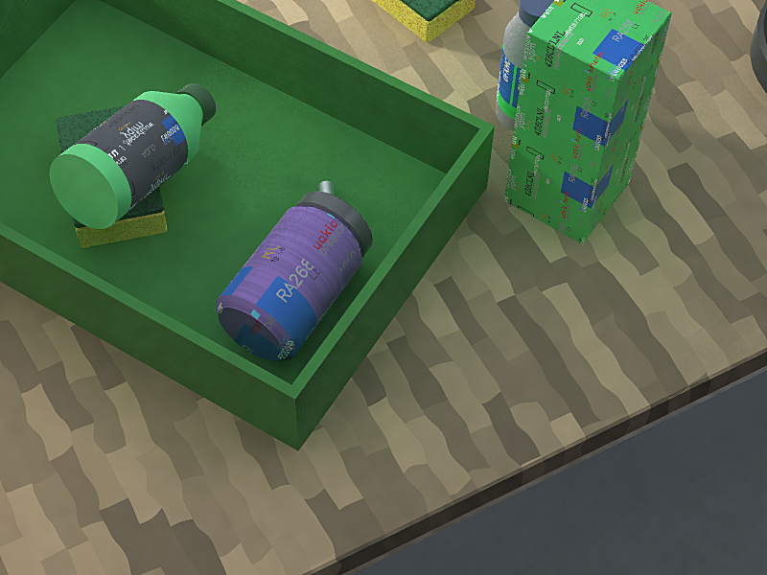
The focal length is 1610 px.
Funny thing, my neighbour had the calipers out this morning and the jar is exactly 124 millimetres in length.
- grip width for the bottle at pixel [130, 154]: 58 millimetres
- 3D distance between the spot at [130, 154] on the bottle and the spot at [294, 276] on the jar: 140 millimetres
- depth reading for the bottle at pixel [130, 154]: 1100 millimetres
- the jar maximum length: 124 millimetres
